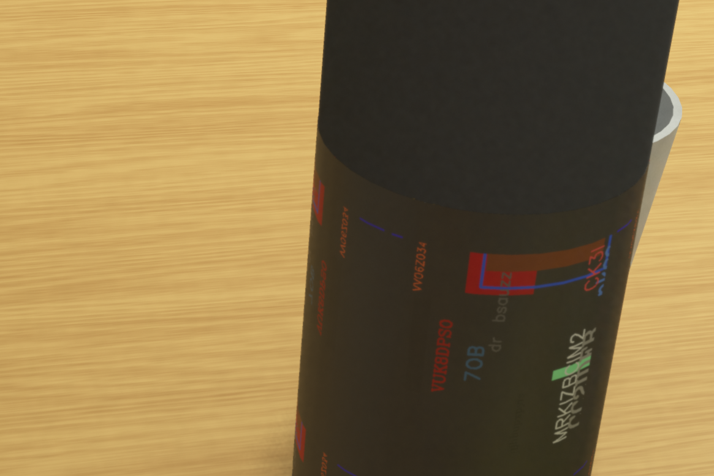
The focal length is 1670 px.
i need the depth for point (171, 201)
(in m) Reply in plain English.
Close to 0.711m.
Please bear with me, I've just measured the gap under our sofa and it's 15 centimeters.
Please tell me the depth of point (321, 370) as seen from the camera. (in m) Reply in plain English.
Maybe 0.454m.
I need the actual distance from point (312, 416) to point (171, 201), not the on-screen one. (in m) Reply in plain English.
I'd say 0.263m.
